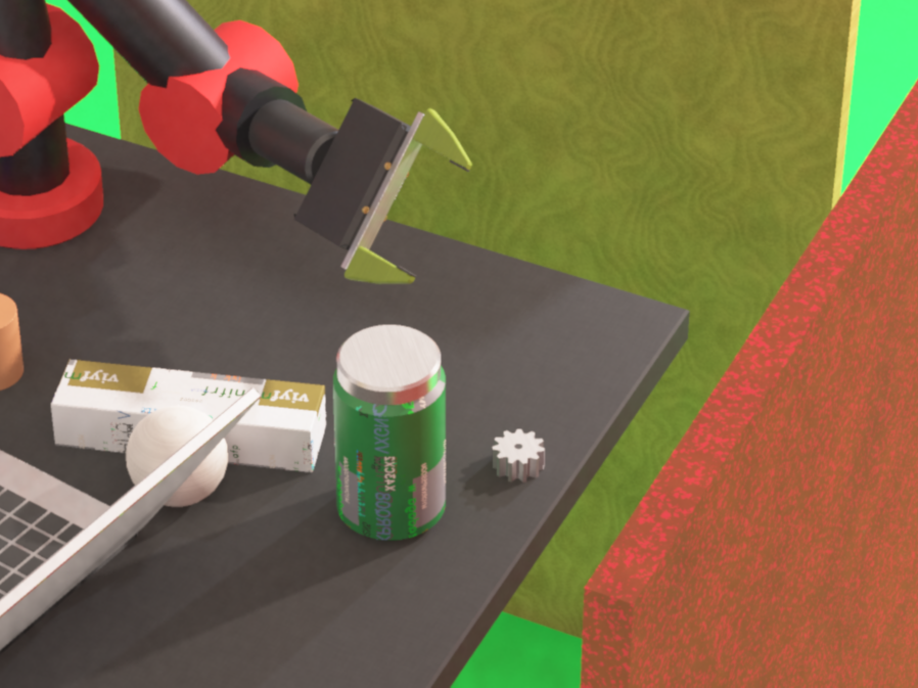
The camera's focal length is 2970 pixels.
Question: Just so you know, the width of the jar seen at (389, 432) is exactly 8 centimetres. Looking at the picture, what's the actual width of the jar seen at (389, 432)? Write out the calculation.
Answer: True span ≈ 8.0 cm (from the question)
So the width is 8.0 cm.
